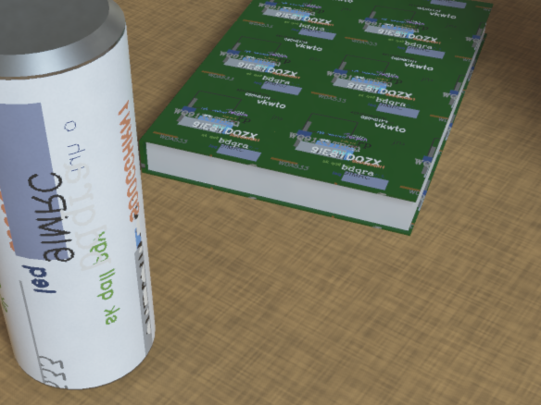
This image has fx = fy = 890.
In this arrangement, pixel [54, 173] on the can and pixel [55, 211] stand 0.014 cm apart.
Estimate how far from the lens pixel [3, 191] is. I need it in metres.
0.251 m
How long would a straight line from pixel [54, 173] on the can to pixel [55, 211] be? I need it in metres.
About 0.014 m, going by the photo. Is 0.014 cm a typo?
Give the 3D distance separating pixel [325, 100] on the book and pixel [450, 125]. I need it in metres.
0.064 m
